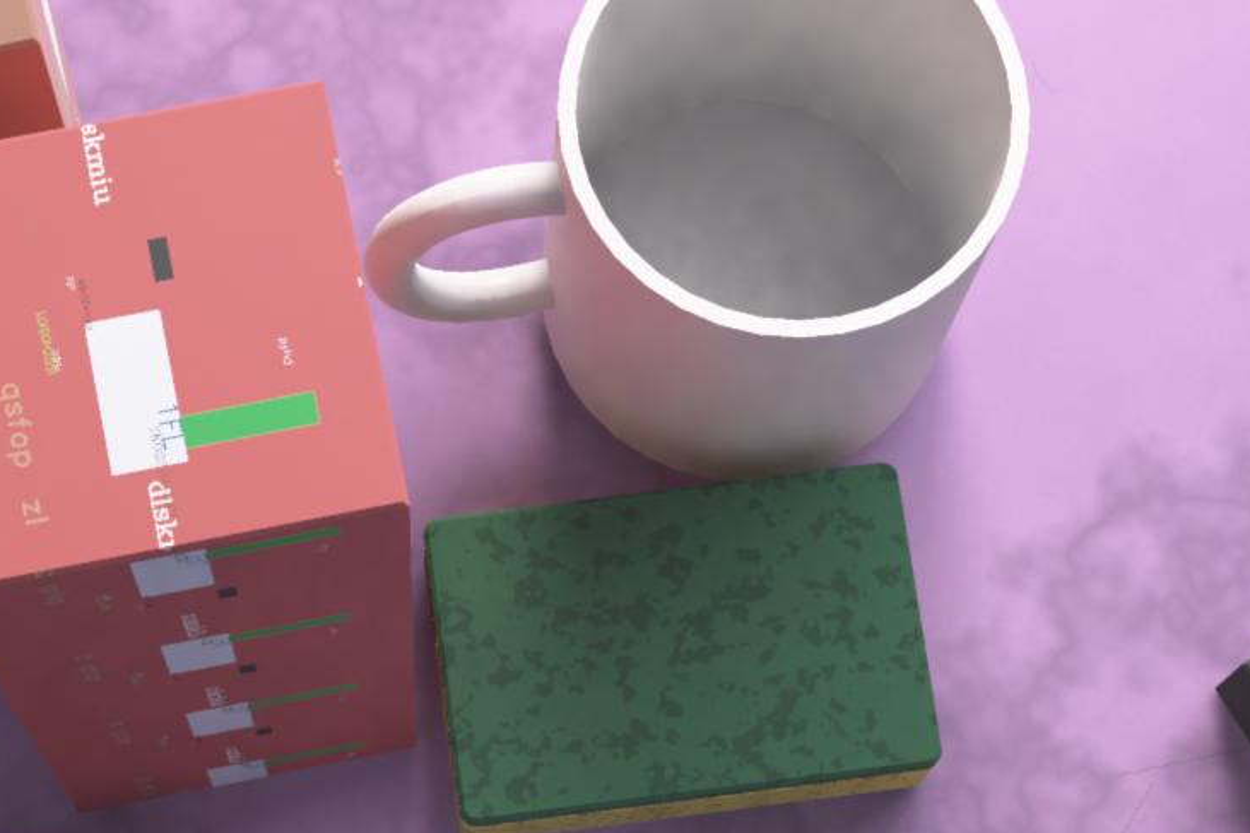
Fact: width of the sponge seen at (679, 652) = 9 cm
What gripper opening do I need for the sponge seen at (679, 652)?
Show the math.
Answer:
Physical size ≈ 9.0 cm (your figure)
Answer: 9.0 cm
